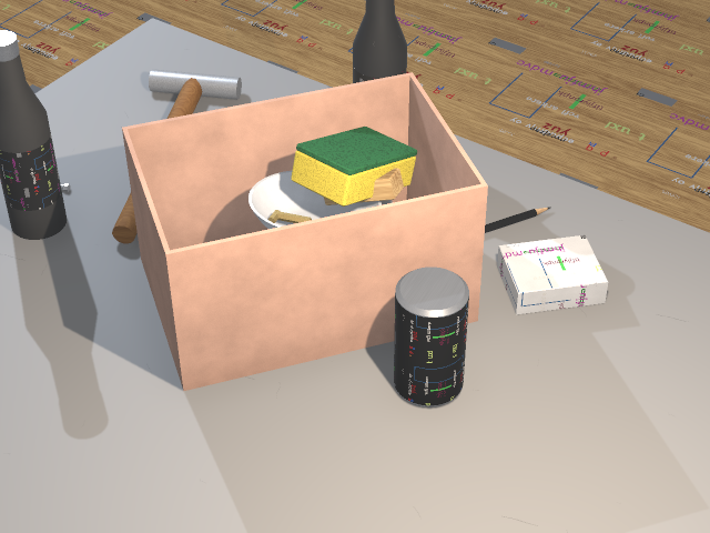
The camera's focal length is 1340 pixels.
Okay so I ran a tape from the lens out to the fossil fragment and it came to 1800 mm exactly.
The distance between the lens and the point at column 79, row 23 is 3188 mm.
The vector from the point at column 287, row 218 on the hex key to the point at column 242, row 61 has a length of 464 mm.
